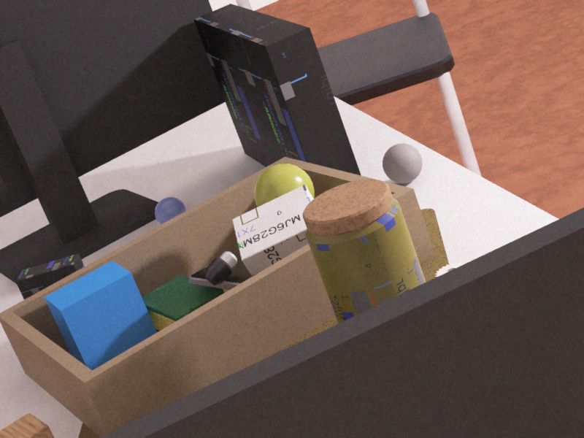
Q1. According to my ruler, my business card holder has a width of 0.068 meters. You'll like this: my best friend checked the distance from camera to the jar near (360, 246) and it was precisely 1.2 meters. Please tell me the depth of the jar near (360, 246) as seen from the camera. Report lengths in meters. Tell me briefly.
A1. 1.2 meters from the camera.

